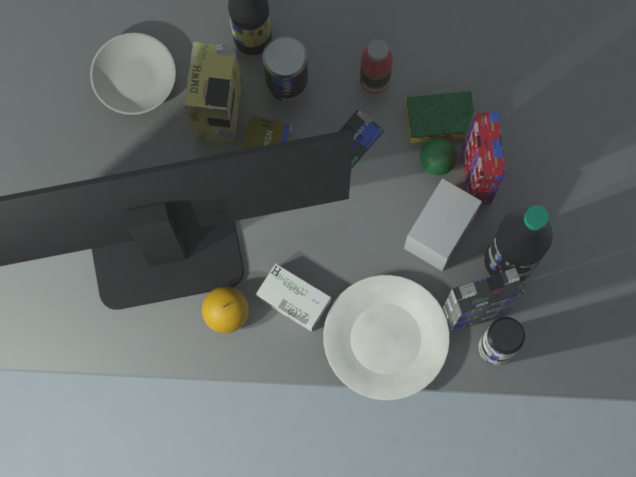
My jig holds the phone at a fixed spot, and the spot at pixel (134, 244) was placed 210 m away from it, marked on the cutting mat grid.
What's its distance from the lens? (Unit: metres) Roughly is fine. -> 210 m can't be right. It looks like about 2.3 m.
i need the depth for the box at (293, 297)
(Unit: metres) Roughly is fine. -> 2.2 m
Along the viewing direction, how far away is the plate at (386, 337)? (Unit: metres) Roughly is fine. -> 2.3 m
